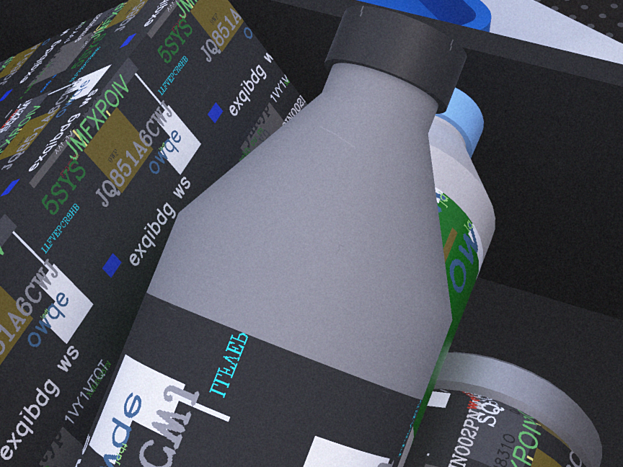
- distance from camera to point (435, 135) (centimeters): 35.1
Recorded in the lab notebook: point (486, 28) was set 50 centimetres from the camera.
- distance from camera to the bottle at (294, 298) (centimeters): 20.6
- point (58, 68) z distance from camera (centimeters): 35.3
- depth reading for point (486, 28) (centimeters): 50
